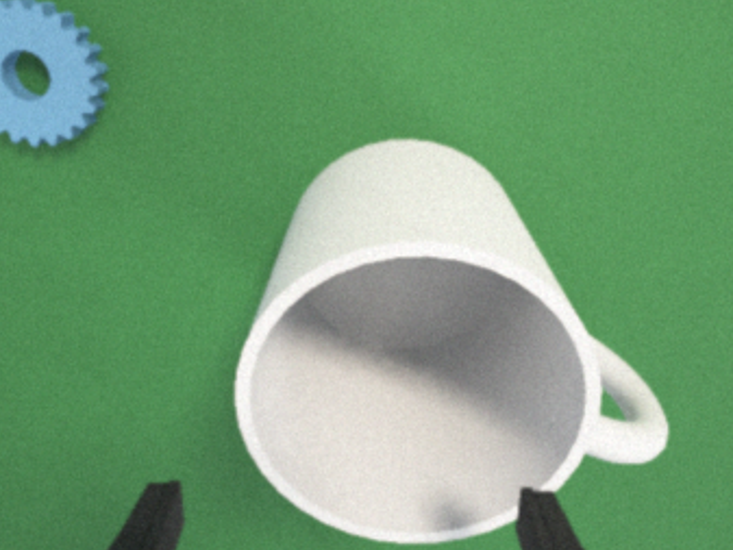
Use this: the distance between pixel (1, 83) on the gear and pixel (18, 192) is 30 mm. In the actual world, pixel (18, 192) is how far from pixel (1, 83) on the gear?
30 mm.
